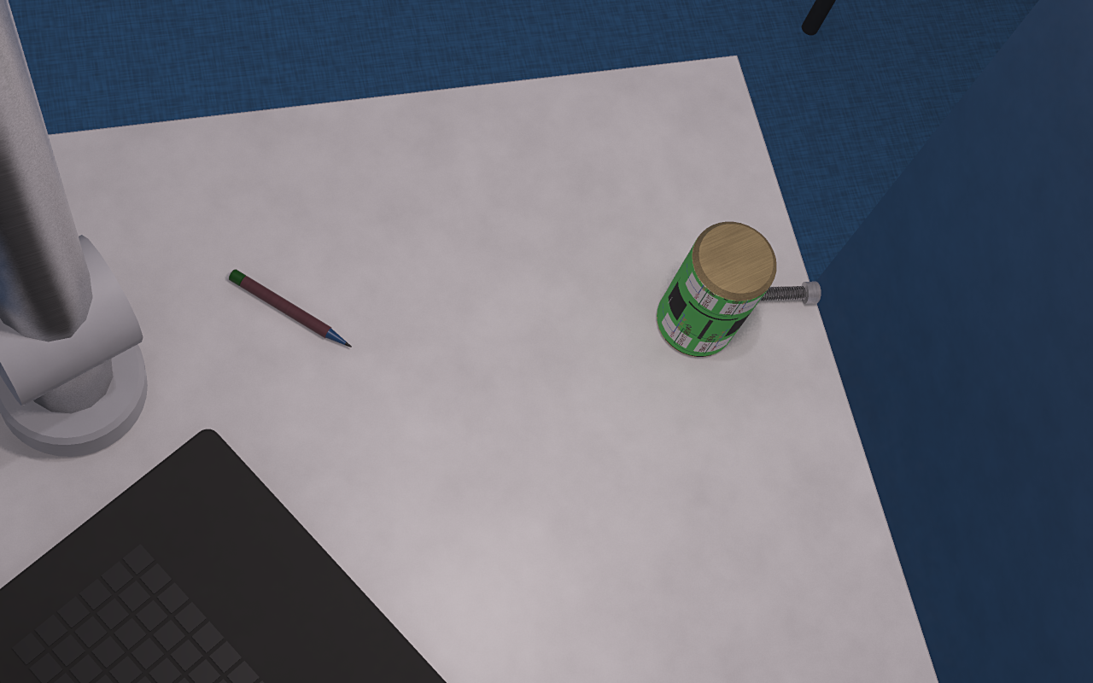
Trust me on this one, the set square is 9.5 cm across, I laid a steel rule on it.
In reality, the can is 6.4 cm wide.
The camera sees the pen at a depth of 120.3 cm.
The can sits 114.9 cm from the camera.
